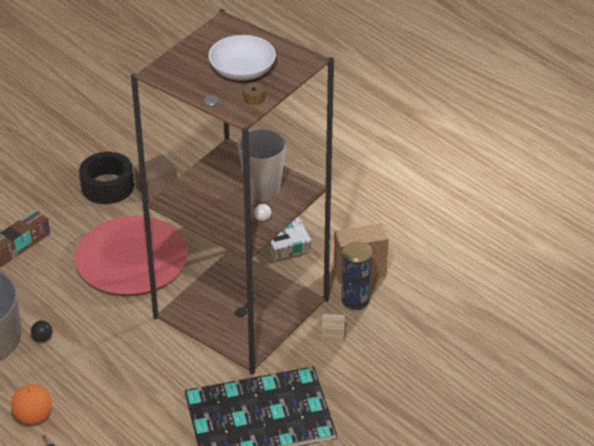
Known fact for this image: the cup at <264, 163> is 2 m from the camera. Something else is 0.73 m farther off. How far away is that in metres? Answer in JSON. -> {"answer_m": 2.73}
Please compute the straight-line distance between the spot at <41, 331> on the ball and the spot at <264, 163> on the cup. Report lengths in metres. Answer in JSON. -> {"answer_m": 0.43}
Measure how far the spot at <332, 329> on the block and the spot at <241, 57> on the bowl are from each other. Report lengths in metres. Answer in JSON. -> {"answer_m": 0.45}
